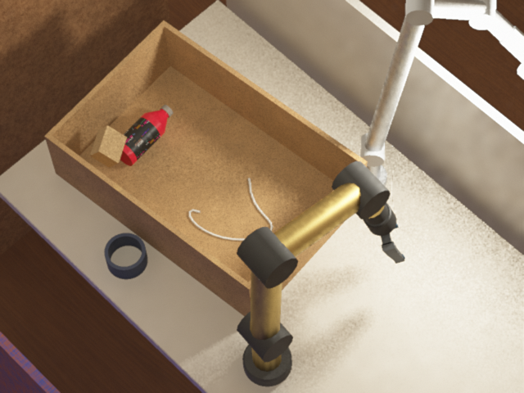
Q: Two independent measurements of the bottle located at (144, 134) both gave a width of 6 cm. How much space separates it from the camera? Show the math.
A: True span ≈ 6.0 cm (given)
Endpoints: (134, 123), (154, 143)
Span in the image = √((154 − 134)² + (143 − 123)²) = 28 px
Focal length ≈ 1670 px
Distance = focal length × true span / span in the image = 1670 × 6.0 / 28 = 357.9 cm
